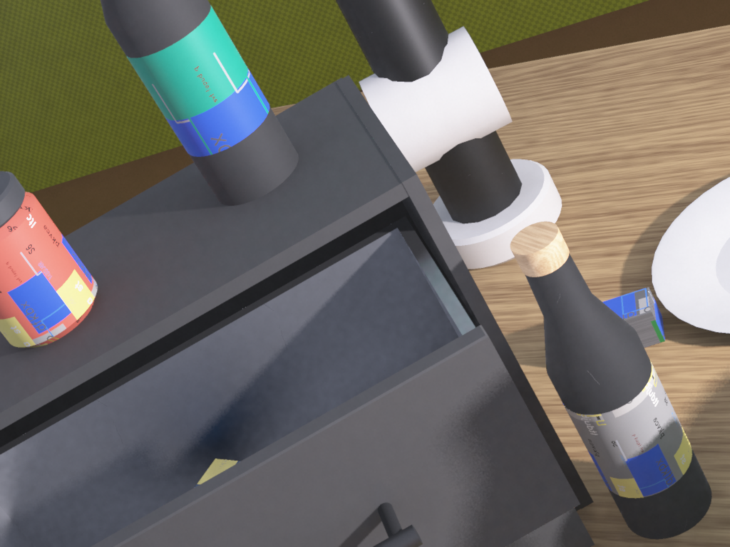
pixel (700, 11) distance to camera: 334.9 centimeters
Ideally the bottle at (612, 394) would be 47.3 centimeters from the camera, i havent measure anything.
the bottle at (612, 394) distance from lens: 85.8 centimeters
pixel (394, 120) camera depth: 119.1 centimeters
